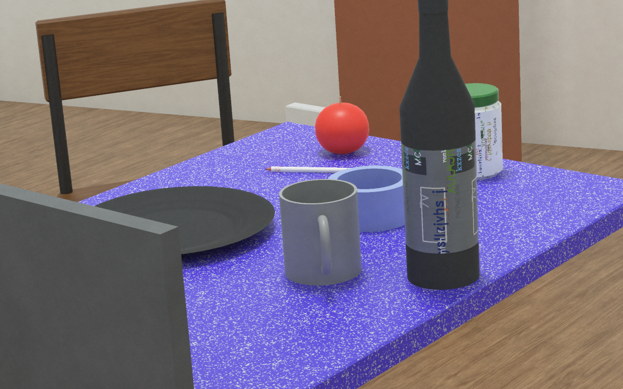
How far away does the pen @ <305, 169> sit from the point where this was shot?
1.96 m
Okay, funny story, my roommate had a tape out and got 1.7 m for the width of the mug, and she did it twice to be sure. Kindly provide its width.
1.7 m can't be right. It looks like about 0.08 m.
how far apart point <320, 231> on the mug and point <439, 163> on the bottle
0.14 m
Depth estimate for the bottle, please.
1.52 m
